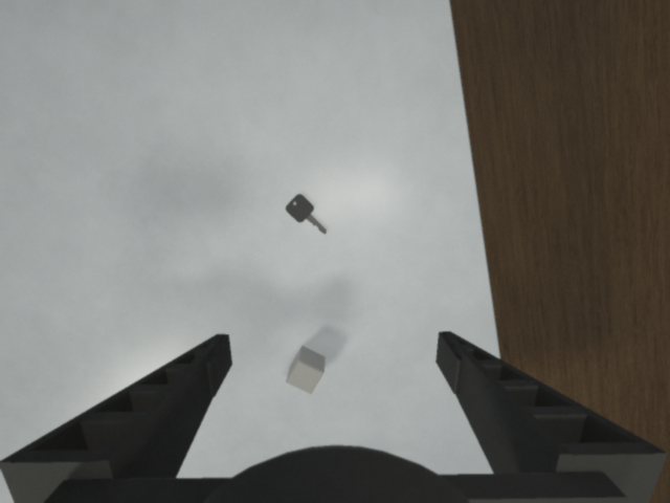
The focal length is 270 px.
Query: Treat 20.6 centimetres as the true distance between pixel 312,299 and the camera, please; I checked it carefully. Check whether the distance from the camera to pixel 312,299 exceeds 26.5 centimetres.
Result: no
